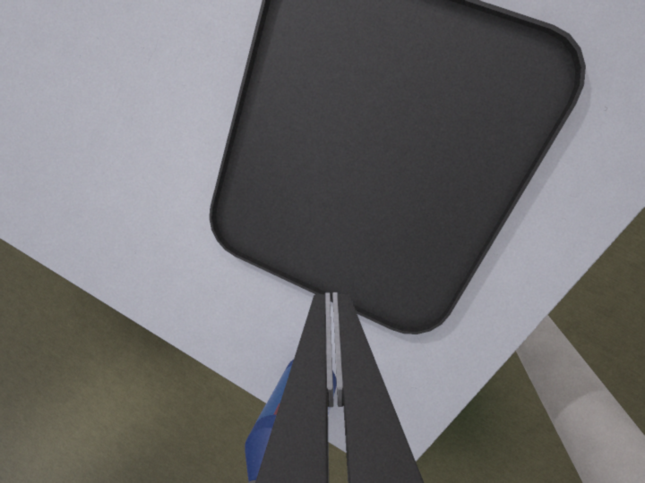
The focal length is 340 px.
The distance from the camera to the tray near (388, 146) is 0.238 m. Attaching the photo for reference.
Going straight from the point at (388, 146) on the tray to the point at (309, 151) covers 0.058 m.
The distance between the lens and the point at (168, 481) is 1.477 m.
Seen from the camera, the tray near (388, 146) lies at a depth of 0.238 m.
